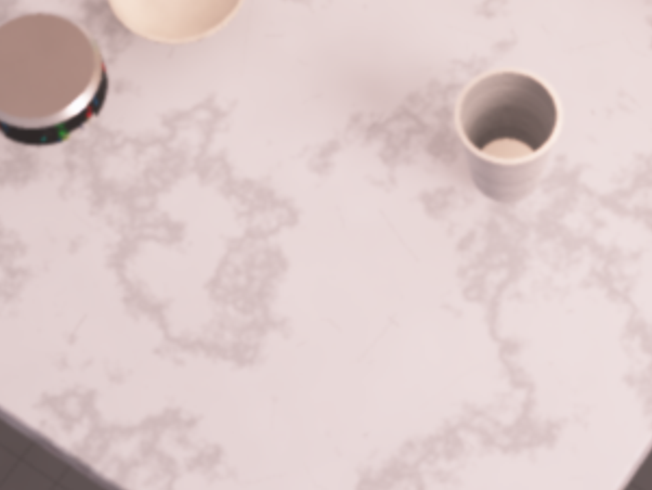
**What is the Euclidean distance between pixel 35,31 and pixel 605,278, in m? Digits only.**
0.4

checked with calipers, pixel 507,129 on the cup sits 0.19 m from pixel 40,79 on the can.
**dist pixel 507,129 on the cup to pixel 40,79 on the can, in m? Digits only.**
0.19

